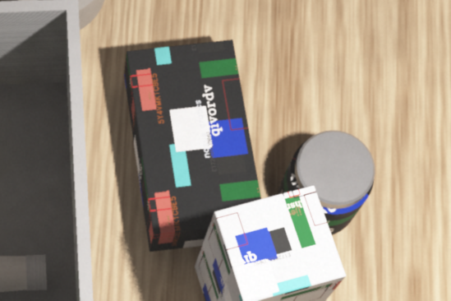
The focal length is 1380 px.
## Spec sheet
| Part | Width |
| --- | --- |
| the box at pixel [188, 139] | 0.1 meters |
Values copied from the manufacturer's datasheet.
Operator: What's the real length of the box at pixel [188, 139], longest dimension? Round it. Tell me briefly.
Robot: The span of the box at pixel [188, 139] along its longest direction is 0.17 meters.
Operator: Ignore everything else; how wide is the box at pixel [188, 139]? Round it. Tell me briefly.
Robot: The physical width of the box at pixel [188, 139] comes out to 0.1 meters.
